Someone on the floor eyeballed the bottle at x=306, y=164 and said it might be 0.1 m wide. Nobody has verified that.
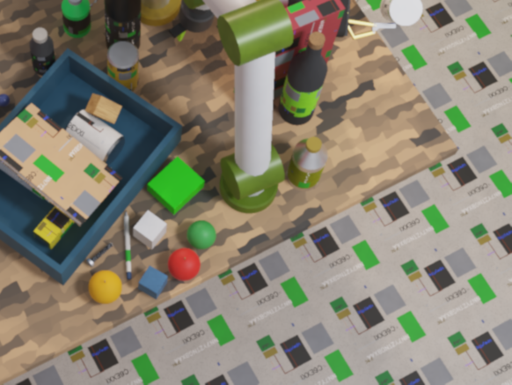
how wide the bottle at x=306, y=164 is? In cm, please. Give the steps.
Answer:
Depth ≈ 230.0 cm
Edges: (291, 158), (322, 168)
Apparent span = √((322 − 291)² + (168 − 158)²) = 33 px
Focal length ≈ 1160 px
Real span = depth × apparent span ÷ focal length = 230.0 × 33 ÷ 1160 = 6.5 cm
